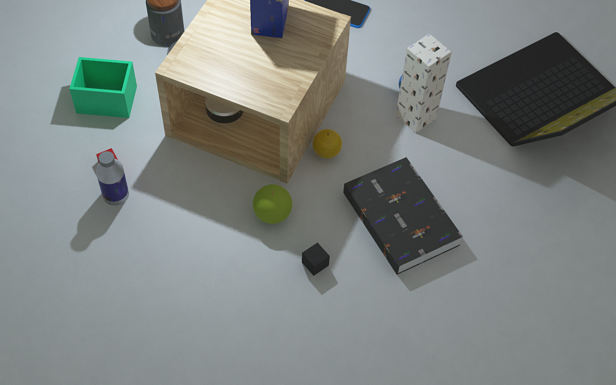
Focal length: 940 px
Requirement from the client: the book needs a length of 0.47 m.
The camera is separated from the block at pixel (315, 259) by 1.86 m.
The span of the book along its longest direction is 0.22 m.
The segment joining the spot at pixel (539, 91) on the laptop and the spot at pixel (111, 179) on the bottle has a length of 0.98 m.
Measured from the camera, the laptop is 2.15 m away.
